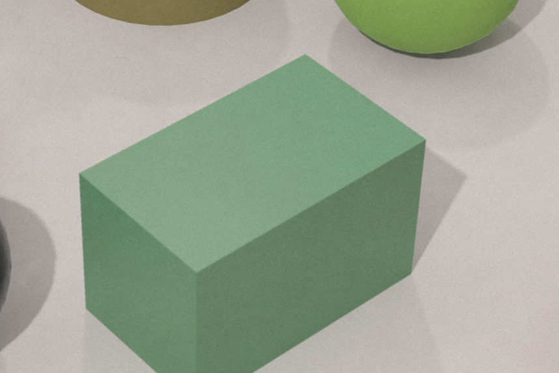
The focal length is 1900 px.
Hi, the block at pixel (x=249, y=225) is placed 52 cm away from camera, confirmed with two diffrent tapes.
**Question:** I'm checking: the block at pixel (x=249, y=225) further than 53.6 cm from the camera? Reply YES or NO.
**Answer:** NO.

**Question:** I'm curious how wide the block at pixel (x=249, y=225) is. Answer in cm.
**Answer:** Approximately 7.5 cm.

